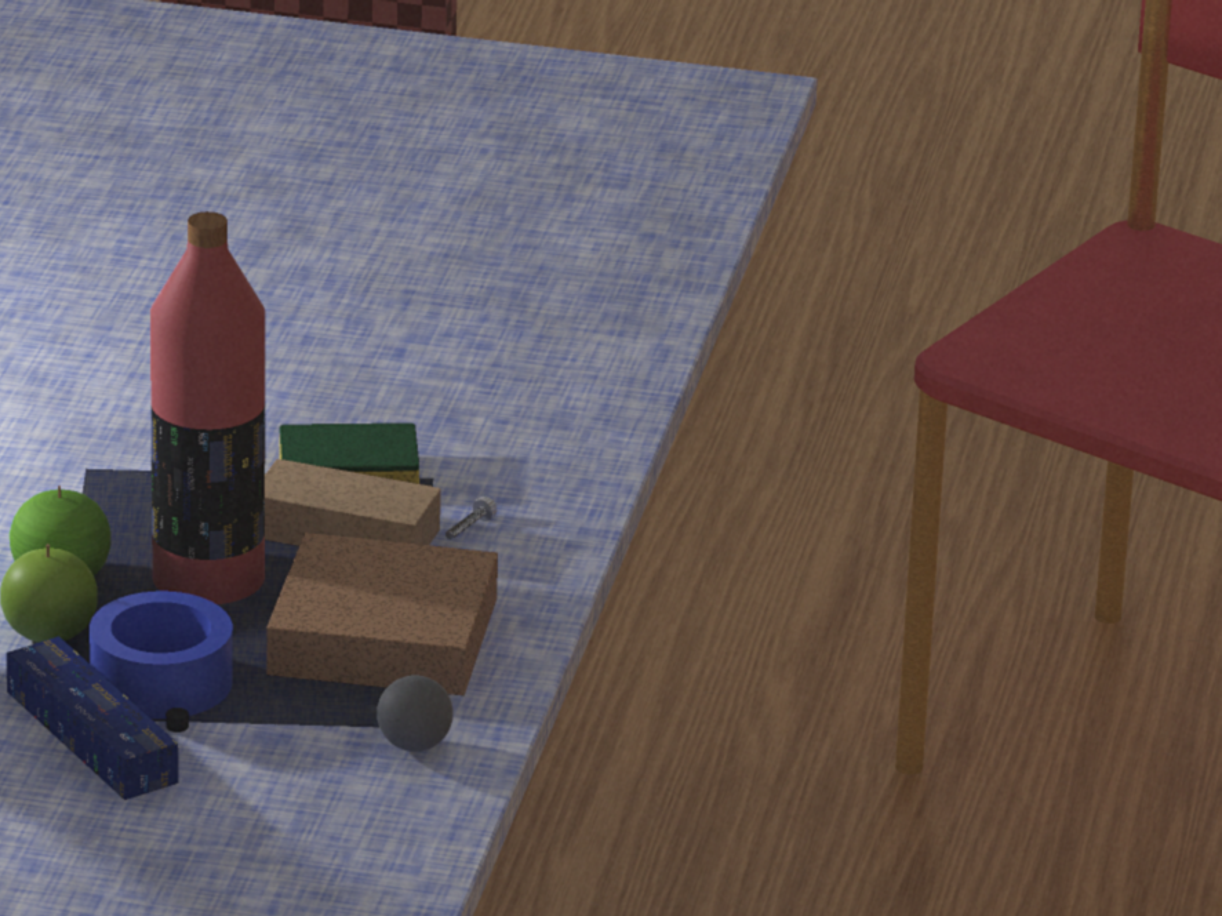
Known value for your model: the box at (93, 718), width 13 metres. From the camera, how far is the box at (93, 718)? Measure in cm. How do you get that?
13 metres can't be right, so I'll go by the picture.
Physical size ≈ 5.6 cm
Opposite edges: (65, 746), (117, 690)
Apparent size = √((117 − 65)² + (746 − 690)²) = 76 px
Focal length ≈ 6080 px
Distance from the camera = focal length × physical size ÷ apparent size = 6080 × 5.6 ÷ 76 = 448.0 cm
